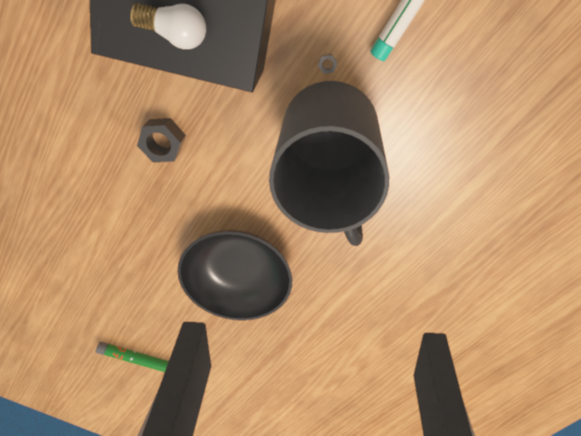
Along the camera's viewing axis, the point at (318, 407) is 590 mm out.
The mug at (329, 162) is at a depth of 398 mm.
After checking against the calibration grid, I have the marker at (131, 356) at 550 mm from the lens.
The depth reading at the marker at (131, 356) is 550 mm.
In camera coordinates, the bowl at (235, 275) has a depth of 480 mm.
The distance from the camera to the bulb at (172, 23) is 276 mm.
